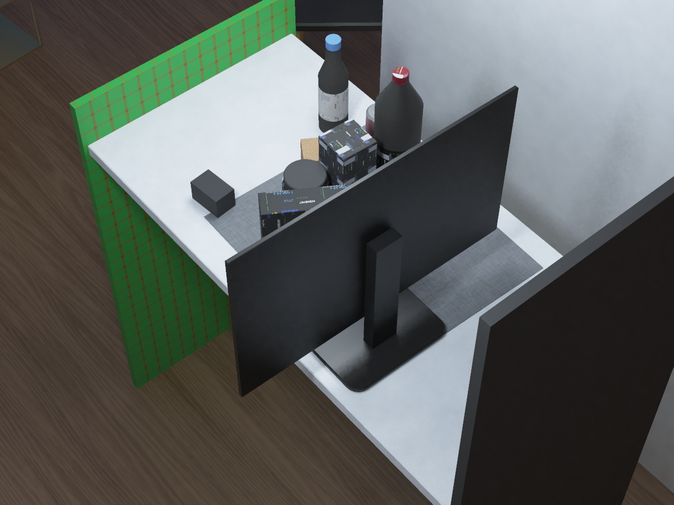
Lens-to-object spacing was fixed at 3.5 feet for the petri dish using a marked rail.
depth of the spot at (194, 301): 10.3 feet
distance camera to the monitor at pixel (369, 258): 6.7 feet
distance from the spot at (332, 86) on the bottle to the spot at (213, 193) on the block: 1 foot
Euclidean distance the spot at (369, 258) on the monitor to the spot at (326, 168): 1.1 feet
